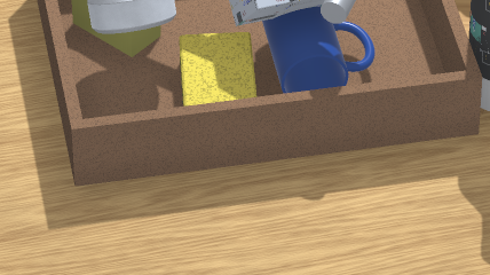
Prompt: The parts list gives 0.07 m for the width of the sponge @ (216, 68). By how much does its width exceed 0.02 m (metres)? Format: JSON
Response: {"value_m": 0.05}

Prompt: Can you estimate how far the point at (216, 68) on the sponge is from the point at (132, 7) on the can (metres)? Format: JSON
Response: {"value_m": 0.11}

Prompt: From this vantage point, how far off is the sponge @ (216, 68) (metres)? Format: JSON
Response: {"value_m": 2.9}

